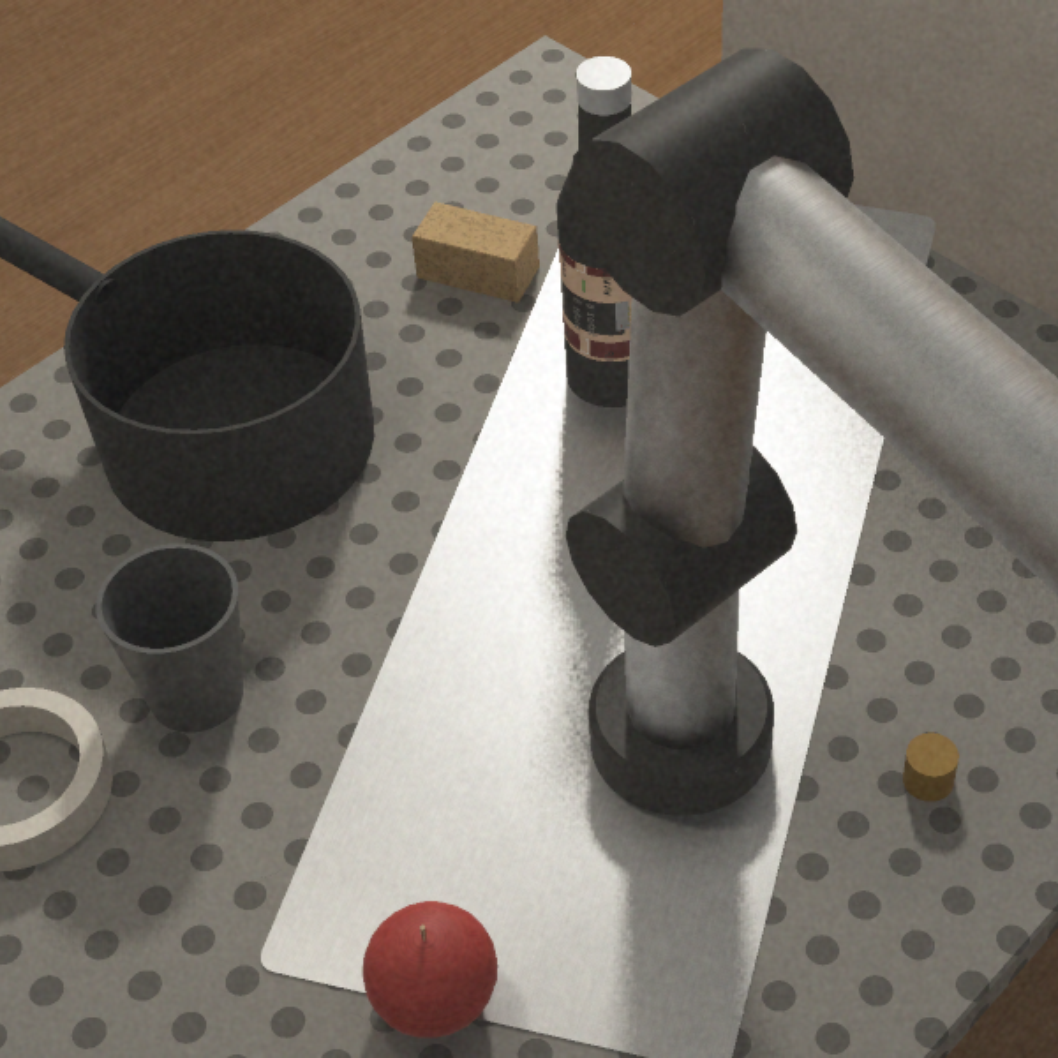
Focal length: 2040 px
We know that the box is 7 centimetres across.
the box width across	7 centimetres
